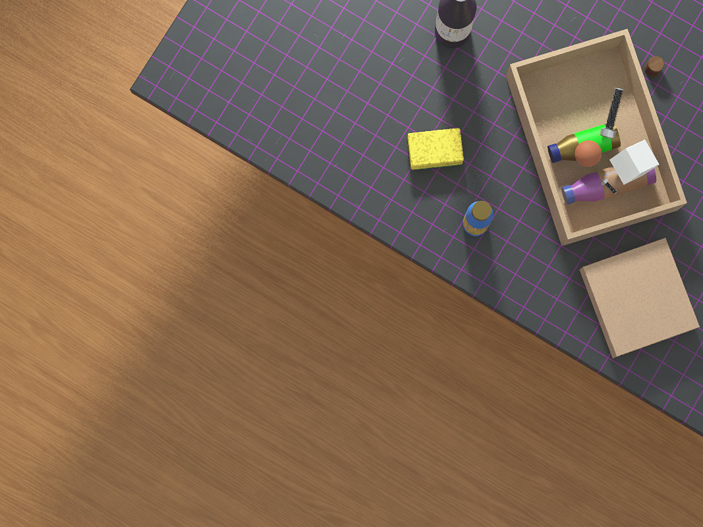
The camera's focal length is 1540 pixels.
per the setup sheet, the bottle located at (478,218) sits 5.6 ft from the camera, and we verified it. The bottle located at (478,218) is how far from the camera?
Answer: 5.6 ft from the camera.
